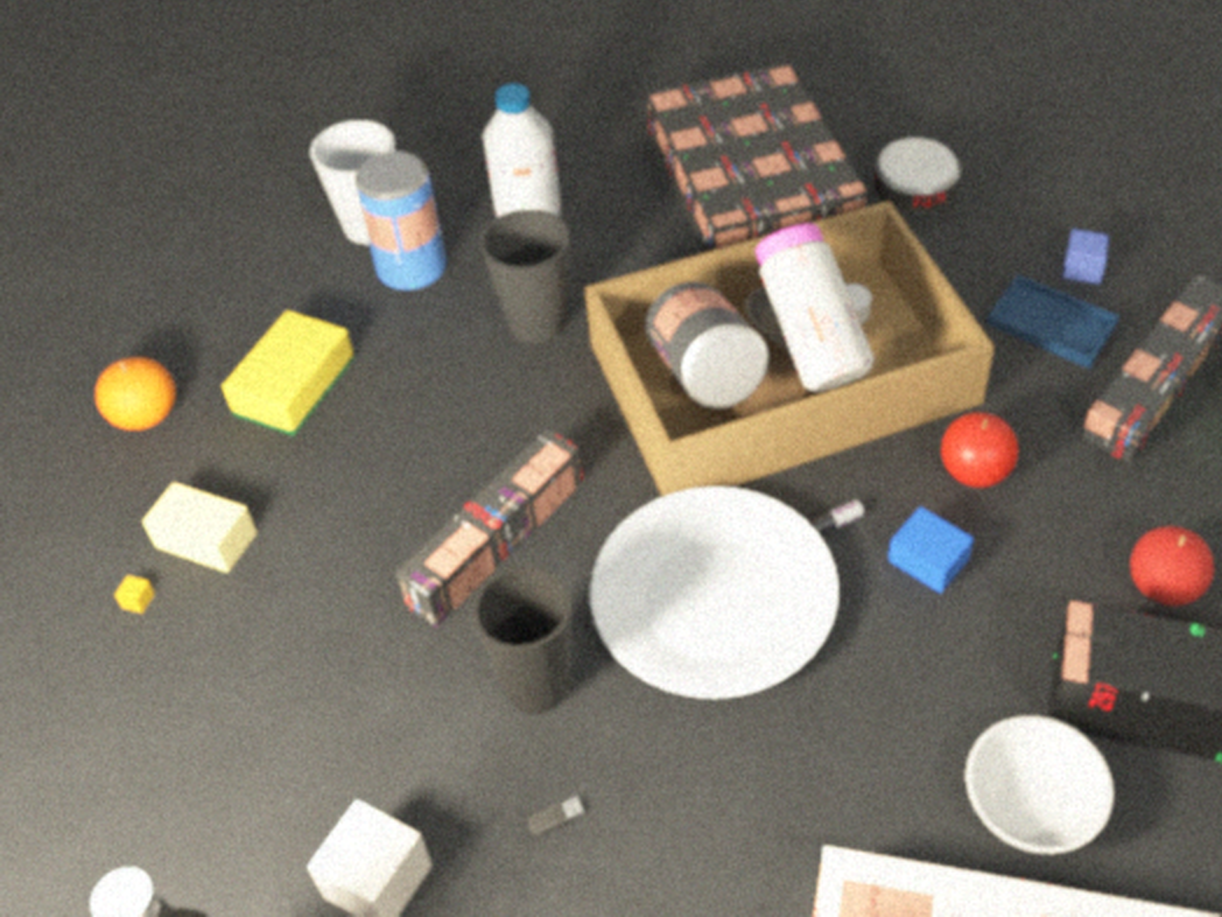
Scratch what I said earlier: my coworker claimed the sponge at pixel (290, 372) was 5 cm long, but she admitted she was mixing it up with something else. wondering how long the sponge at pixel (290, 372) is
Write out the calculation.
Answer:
Depth ≈ 128.6 cm
Edge pixels: (252, 419), (325, 325)
Size in the image = √((325 − 252)² + (419 − 325)²) = 119 px
Focal length ≈ 1460 px
Actual size = depth × size in the image ÷ focal length = 128.6 × 119 ÷ 1460 = 10.5 cm
